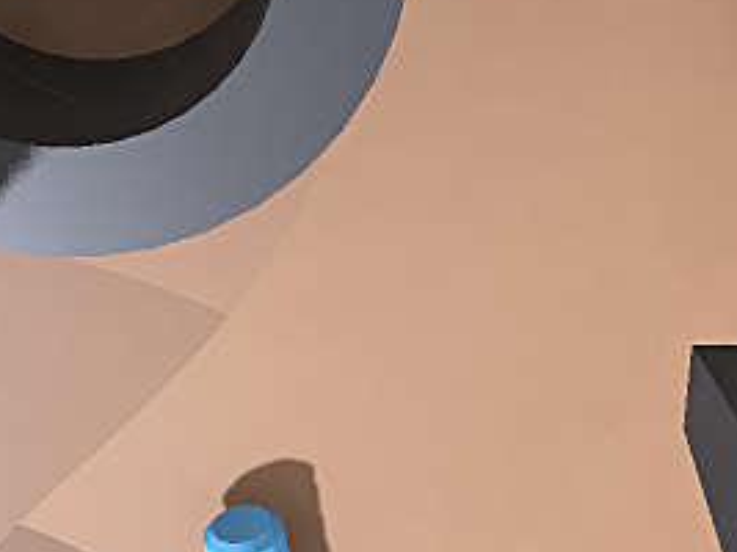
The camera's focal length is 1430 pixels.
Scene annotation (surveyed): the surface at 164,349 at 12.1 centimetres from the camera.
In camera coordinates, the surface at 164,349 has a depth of 12.1 centimetres.
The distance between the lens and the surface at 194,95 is 9.4 centimetres.
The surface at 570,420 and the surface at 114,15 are 5.2 centimetres apart.
